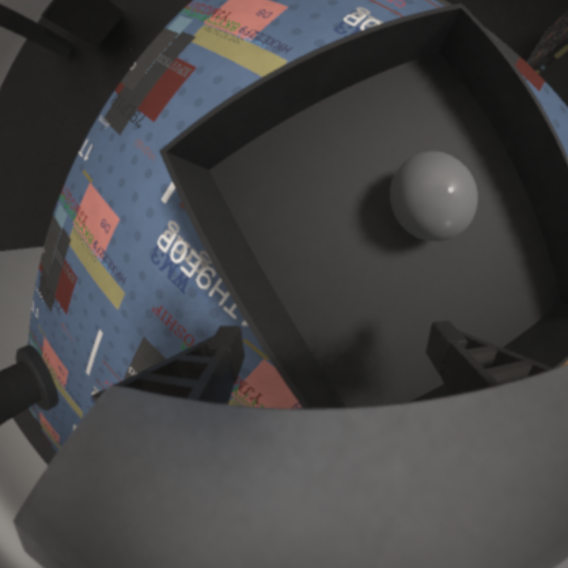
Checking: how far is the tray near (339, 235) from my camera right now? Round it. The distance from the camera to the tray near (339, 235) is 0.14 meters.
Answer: 0.14 meters
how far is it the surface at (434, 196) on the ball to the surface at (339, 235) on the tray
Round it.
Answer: about 0.06 meters
